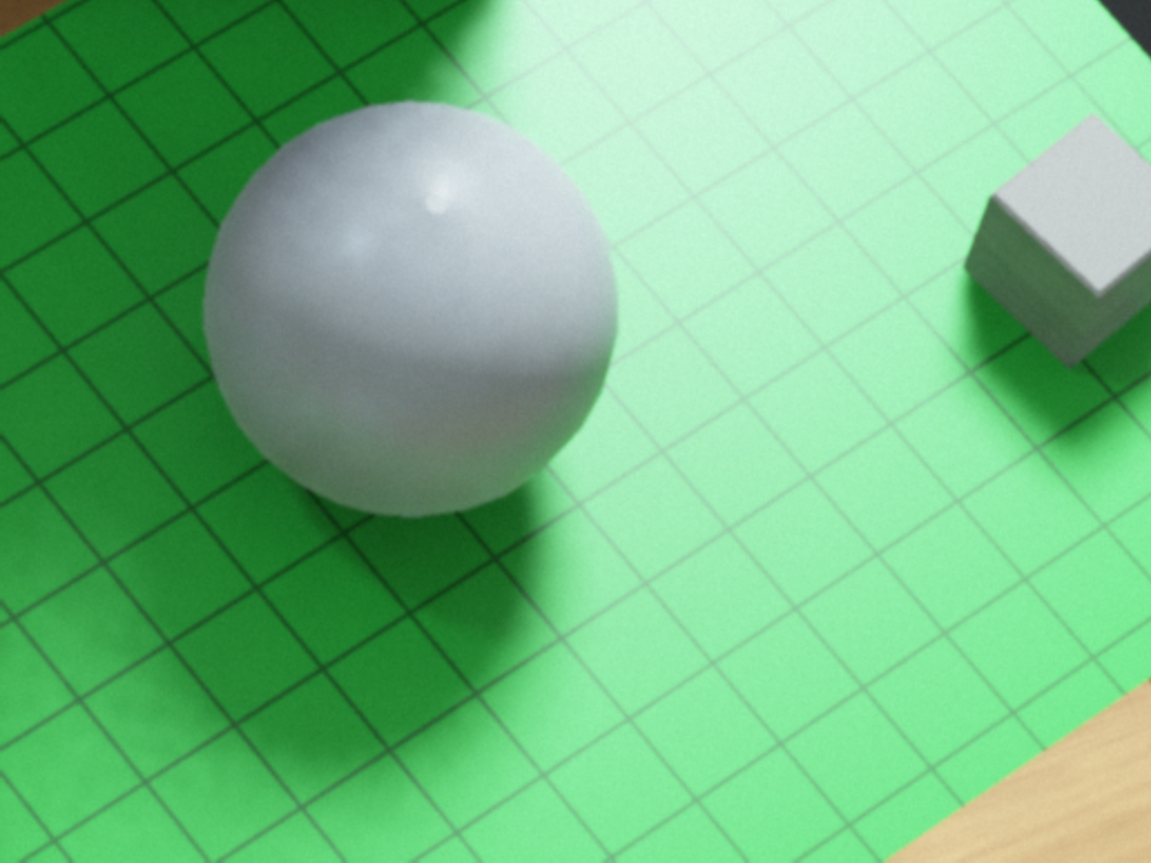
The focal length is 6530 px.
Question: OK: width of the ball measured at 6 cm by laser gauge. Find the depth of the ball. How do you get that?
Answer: True size = 6.0 cm (as stated)
Edge pixels: (212, 254), (610, 363)
Size in the image = √((610 − 212)² + (363 − 254)²) = 413 px
Distance = focal length × true size ÷ size in the image = 6530 × 6.0 ÷ 413 = 94.9 cm
